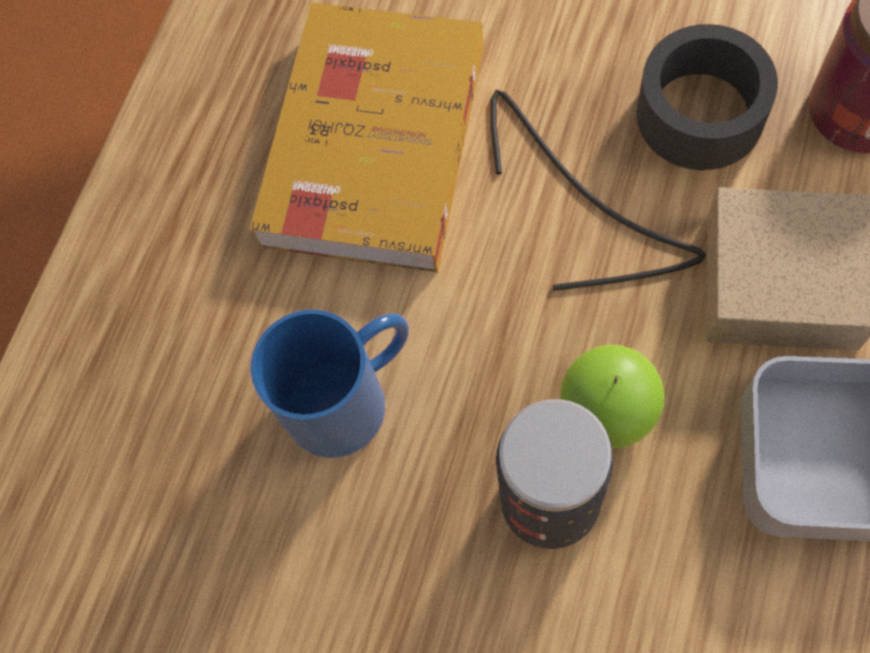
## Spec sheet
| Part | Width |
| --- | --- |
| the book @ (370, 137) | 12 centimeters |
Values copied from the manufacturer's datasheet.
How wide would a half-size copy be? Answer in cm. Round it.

6 centimeters

